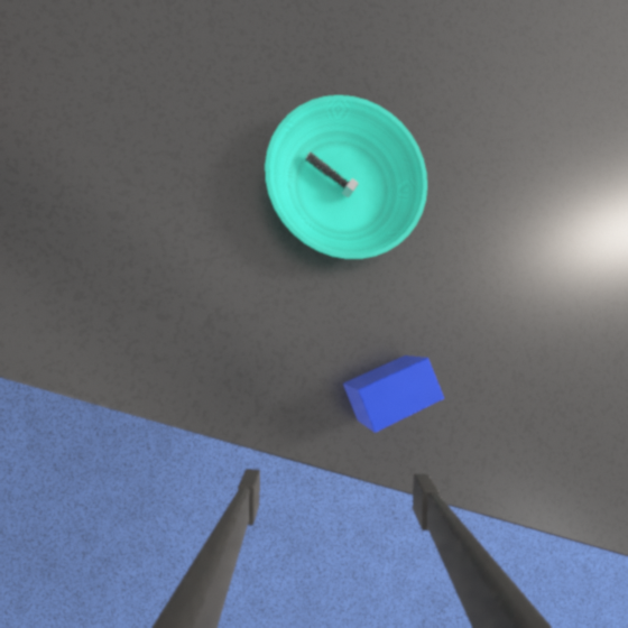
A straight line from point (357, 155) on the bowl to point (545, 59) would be 0.204 meters long.
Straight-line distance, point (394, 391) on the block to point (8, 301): 0.249 meters.
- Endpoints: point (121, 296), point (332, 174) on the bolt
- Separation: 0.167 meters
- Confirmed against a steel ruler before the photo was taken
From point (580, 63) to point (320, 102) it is 0.259 meters.
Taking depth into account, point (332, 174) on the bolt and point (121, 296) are 0.167 meters apart.
